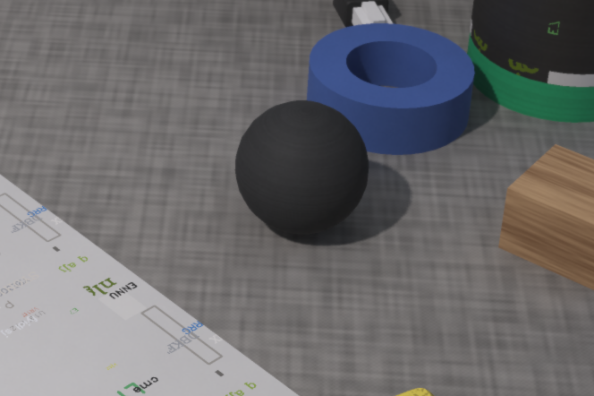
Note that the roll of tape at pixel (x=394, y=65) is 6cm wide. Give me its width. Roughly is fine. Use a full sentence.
Measured across, the roll of tape at pixel (x=394, y=65) comes to 6cm.

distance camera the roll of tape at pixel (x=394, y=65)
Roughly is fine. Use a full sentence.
Relative to the camera, the roll of tape at pixel (x=394, y=65) sits at a depth of 63cm.

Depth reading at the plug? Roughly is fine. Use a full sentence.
The distance between the lens and the plug is 67cm.

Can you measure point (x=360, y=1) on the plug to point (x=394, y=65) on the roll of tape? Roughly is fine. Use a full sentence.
The straight-line distance between point (x=360, y=1) on the plug and point (x=394, y=65) on the roll of tape is 5cm.

